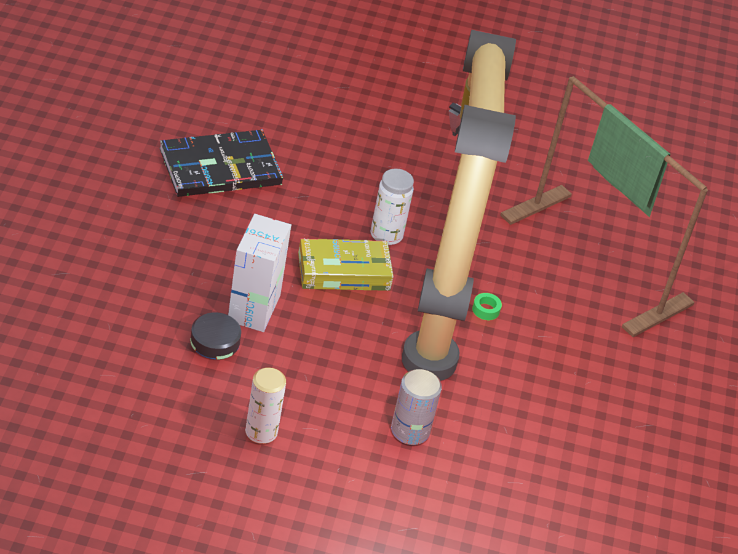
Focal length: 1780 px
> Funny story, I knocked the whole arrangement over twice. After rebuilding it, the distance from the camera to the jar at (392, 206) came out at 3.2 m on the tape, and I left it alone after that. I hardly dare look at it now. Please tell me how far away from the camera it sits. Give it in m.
3.2
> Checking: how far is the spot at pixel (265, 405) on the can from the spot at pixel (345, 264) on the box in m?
0.4
